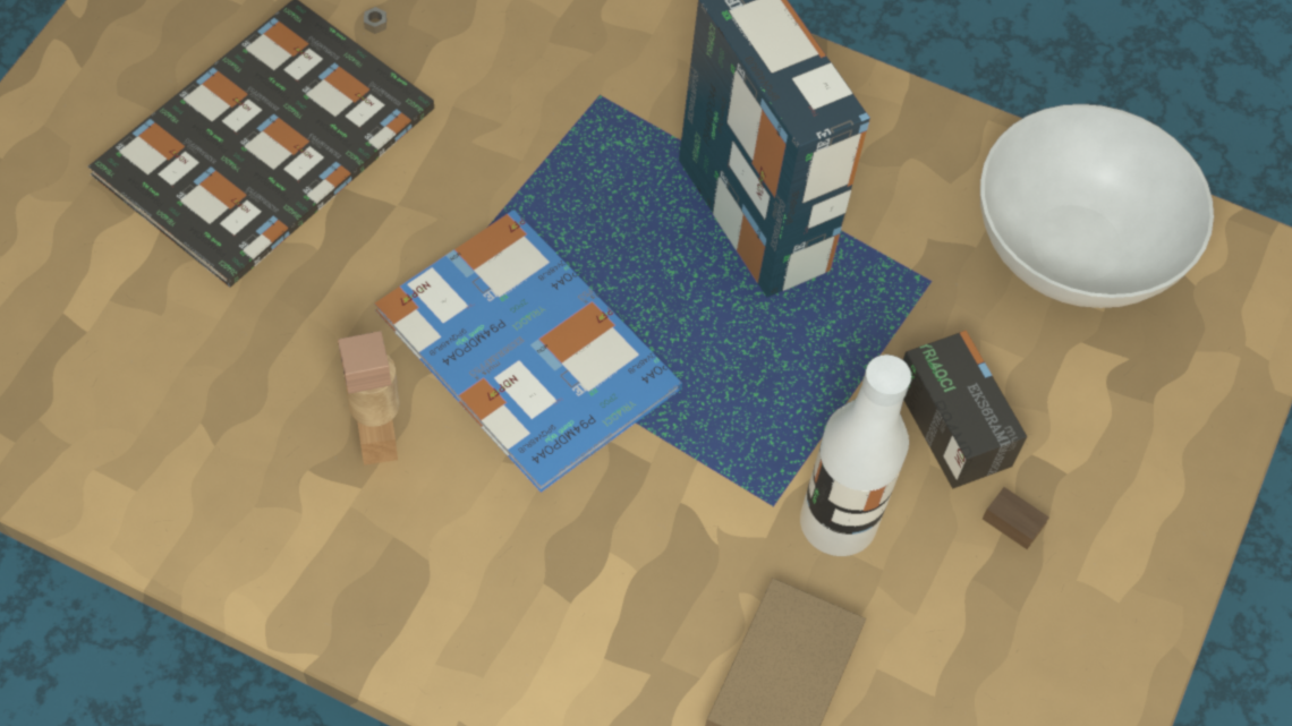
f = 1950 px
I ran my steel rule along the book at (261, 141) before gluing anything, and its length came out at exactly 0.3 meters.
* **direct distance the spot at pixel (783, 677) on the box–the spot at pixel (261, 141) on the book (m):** 0.78
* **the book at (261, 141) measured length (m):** 0.3
